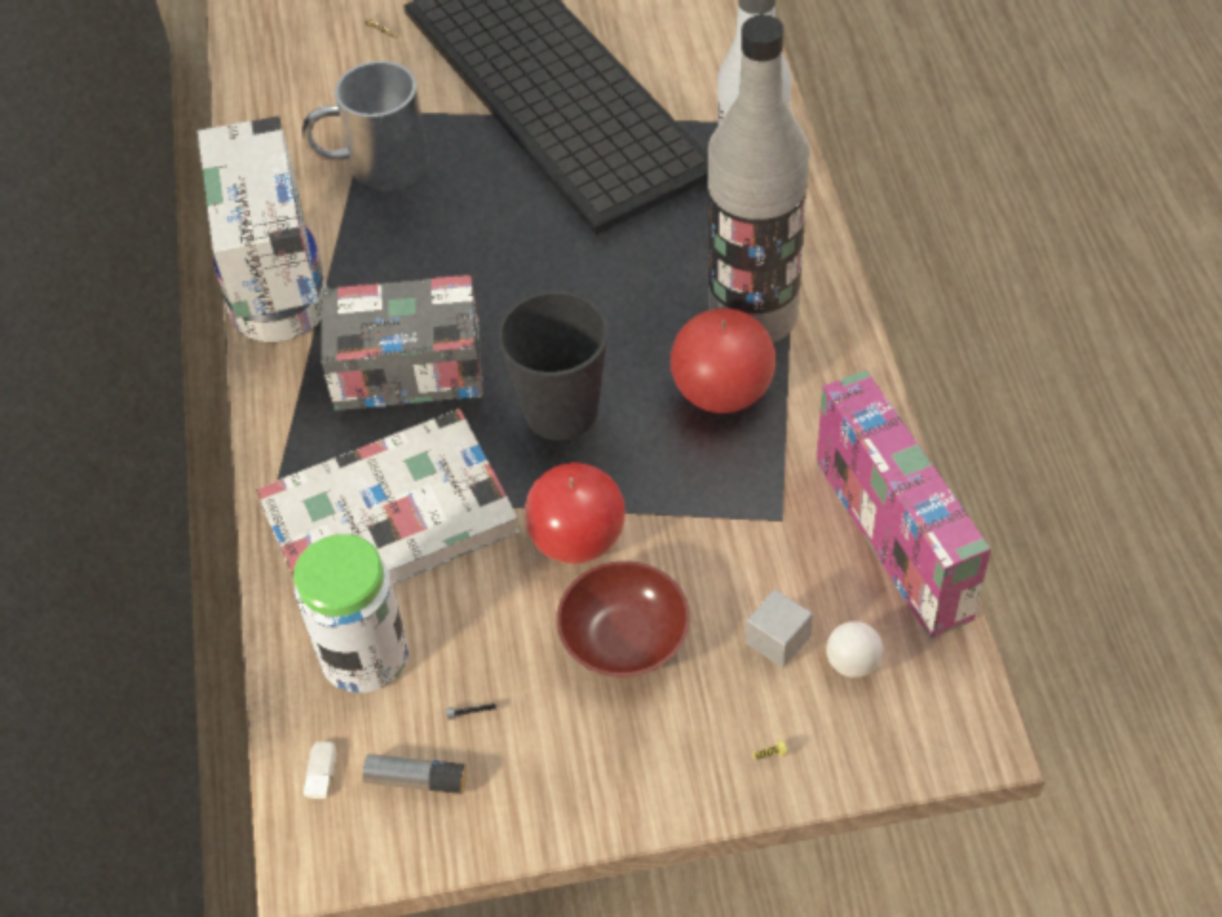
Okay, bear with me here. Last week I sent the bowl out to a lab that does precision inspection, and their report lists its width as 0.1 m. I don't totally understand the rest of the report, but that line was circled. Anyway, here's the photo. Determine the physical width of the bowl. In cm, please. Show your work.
Physical span ≈ 10.0 cm (as stated)
There's nothing to calculate: the width is 10.0 cm.
